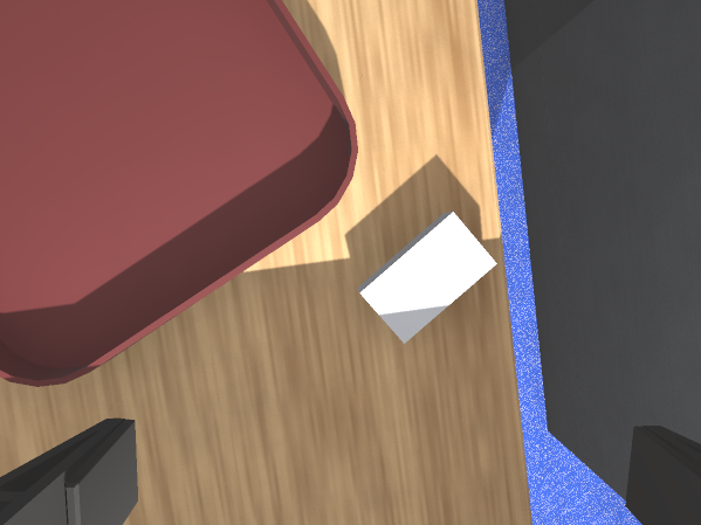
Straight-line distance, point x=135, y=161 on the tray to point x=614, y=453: 80cm.
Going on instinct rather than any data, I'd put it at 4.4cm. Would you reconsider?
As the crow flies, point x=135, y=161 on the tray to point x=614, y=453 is 80cm.
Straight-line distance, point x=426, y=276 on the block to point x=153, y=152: 14.9cm.
